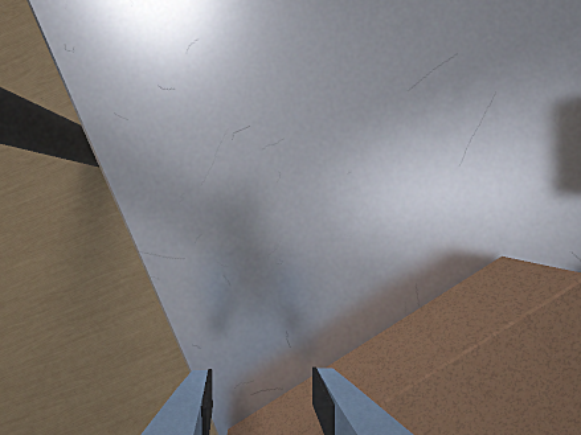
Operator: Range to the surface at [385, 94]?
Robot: approx. 18.5 centimetres
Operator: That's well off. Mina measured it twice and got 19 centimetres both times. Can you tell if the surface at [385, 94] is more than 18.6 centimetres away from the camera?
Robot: yep
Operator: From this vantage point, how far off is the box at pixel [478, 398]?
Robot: approx. 15.4 centimetres
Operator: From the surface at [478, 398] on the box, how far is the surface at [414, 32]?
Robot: approx. 18.1 centimetres
